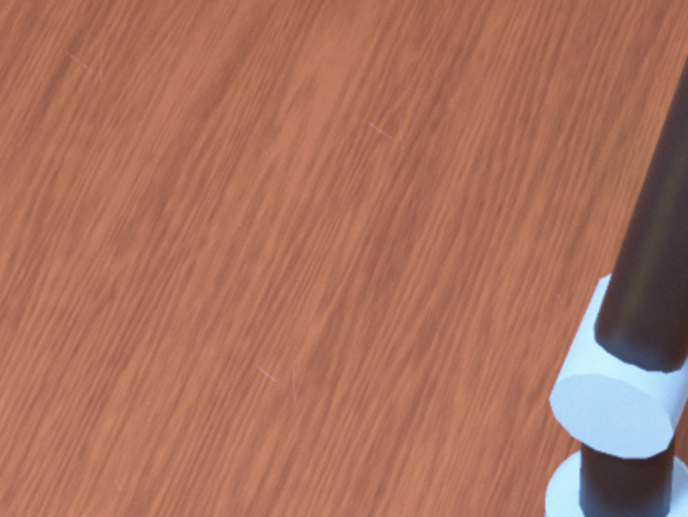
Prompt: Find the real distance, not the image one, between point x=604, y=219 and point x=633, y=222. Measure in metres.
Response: ~0.34 m

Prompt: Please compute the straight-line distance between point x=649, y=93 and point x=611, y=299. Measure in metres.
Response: ~0.38 m

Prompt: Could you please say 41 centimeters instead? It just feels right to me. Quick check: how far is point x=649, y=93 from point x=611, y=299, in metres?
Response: ~0.38 m

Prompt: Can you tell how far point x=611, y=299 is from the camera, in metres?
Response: ~1.33 m

